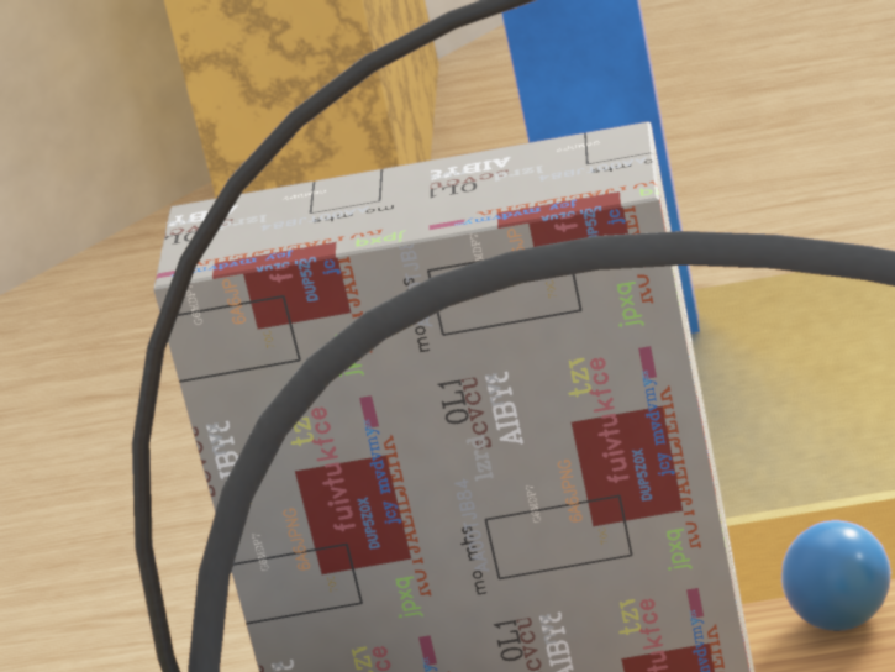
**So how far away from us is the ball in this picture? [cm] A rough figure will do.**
Around 117 cm.

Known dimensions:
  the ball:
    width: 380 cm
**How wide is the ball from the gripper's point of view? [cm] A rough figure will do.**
380 cm can't be right. It looks like about 4 cm.

